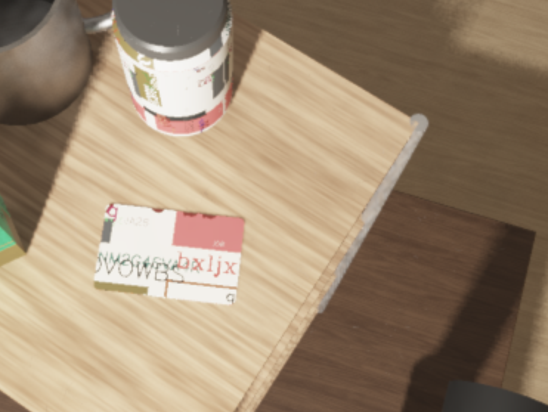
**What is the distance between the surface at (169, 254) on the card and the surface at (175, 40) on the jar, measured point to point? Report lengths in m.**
0.148

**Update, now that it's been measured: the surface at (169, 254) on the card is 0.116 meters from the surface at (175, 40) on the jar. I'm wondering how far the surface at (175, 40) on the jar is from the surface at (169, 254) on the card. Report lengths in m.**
0.116

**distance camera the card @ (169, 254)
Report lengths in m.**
0.436

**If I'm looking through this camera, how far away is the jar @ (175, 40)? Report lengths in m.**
0.363

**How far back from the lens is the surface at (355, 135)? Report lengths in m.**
0.458

